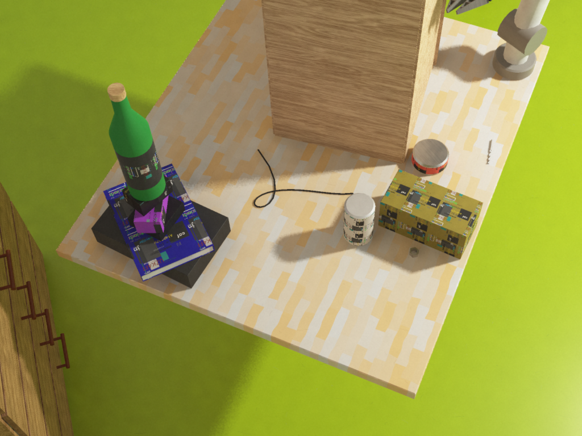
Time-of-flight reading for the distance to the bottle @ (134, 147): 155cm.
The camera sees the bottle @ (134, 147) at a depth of 155cm.
